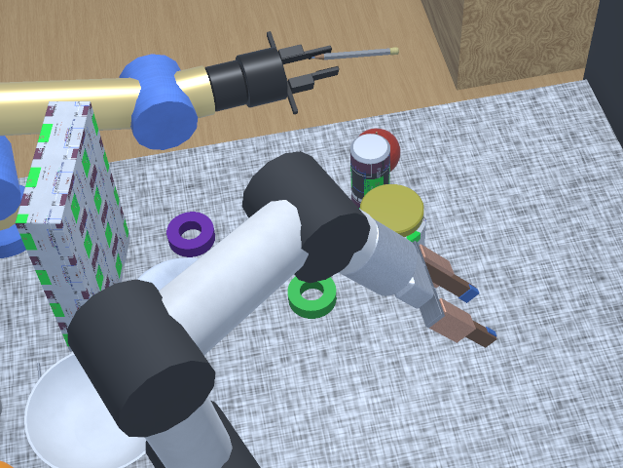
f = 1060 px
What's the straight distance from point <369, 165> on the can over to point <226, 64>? 0.8 feet
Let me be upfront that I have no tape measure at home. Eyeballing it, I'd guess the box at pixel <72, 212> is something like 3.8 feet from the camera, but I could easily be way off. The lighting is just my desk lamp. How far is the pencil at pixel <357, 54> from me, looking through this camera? 4.8 feet
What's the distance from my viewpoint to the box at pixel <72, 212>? 4 feet
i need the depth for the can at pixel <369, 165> 4.5 feet
